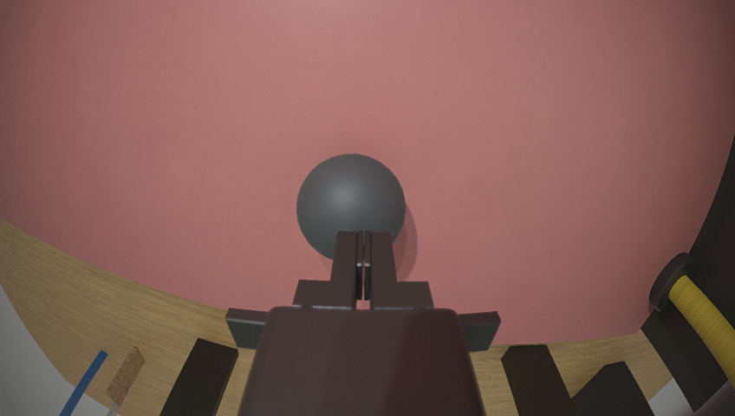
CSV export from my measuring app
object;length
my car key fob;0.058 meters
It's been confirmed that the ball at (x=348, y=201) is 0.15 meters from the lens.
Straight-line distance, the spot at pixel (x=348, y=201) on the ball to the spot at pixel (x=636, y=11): 0.281 meters.
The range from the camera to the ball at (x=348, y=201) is 0.15 meters.
